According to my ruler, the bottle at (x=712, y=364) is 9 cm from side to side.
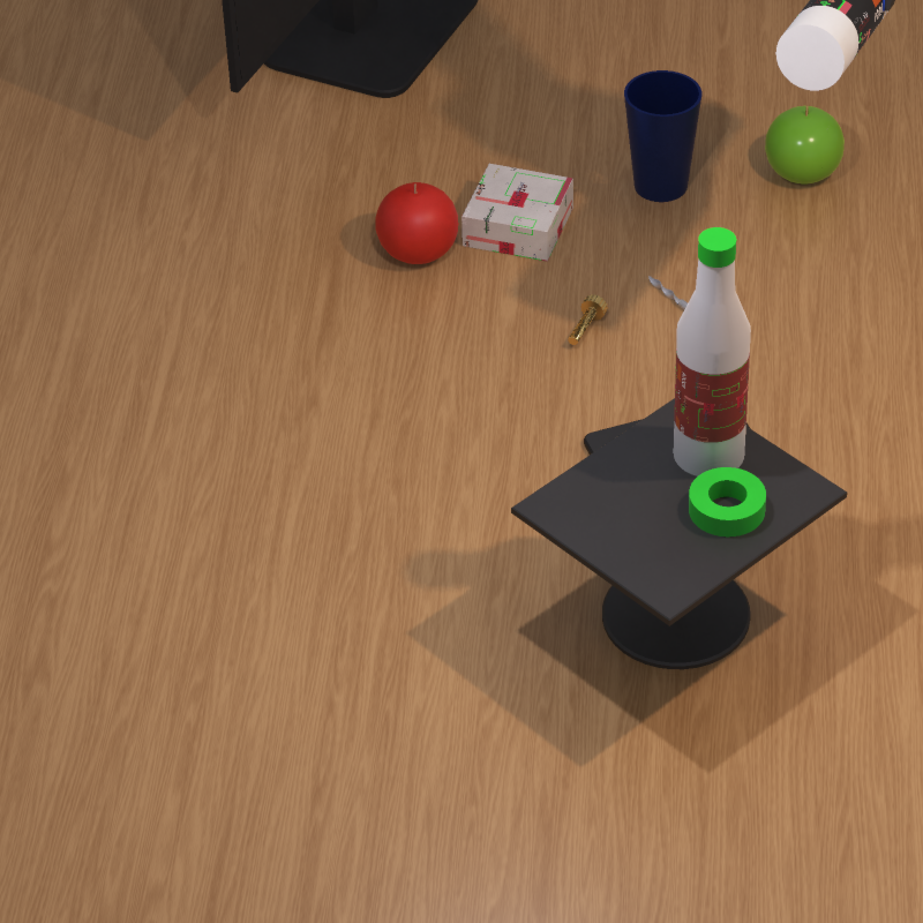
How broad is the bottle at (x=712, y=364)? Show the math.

Real span ≈ 9.0 cm (as stated)
There's nothing to calculate: the width is 9.0 cm.
